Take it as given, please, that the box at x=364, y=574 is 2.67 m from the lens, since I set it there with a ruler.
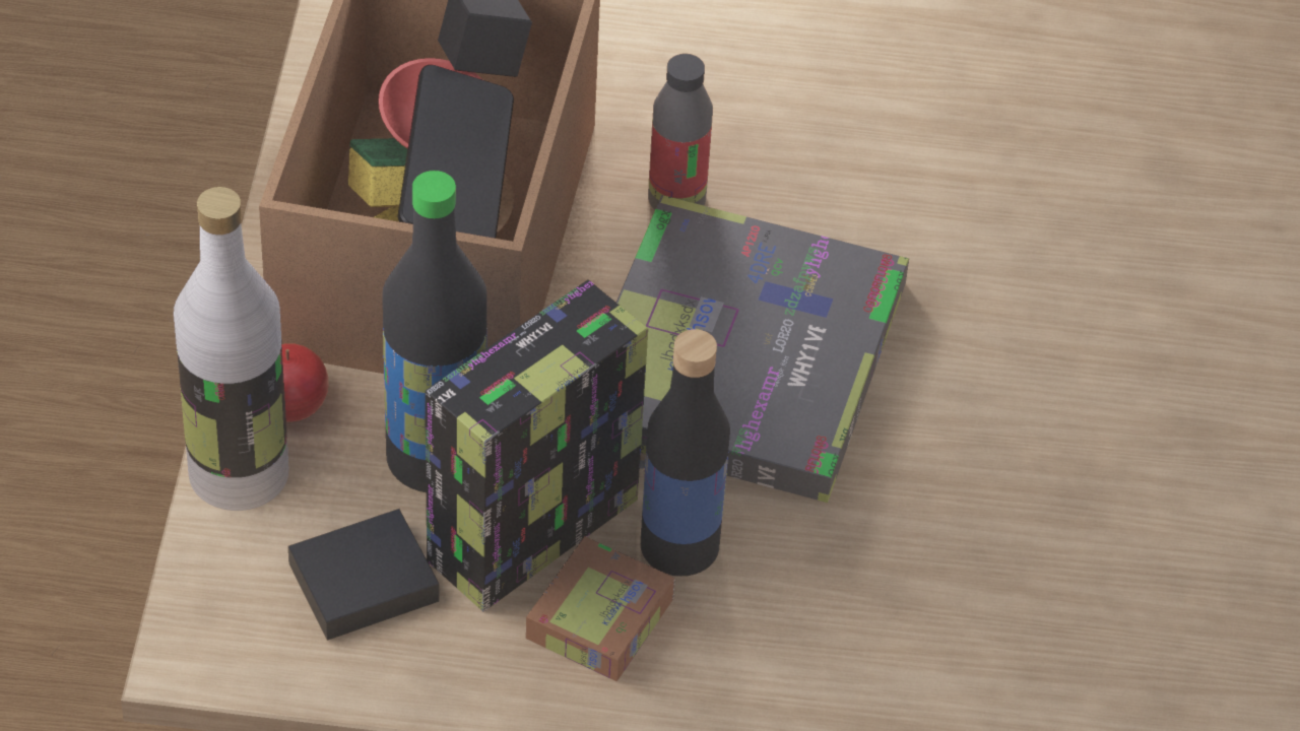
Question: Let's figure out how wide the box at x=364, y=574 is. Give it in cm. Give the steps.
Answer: Distance ≈ 267.0 cm, as given
Endpoints: (303, 594), (422, 553)
Apparent size = √((422 − 303)² + (594 − 553)²) = 126 px
Focal length ≈ 3600 px
Physical size = distance × apparent size / focal length = 267.0 × 126 / 3600 = 9.3 cm
